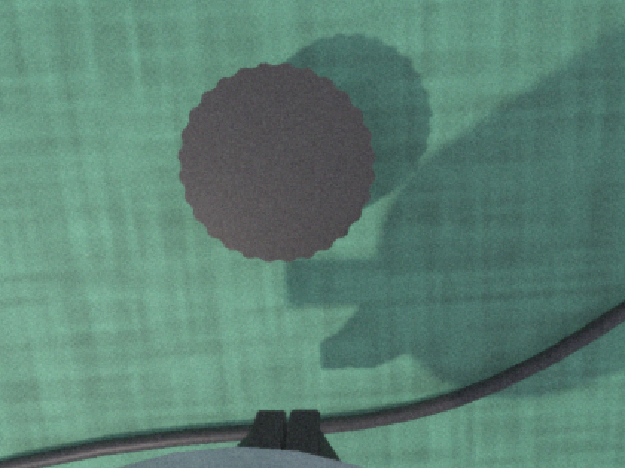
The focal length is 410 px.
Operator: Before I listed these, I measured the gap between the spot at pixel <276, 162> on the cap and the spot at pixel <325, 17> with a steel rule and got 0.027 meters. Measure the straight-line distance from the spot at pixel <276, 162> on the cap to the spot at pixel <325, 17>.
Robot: 0.027 meters
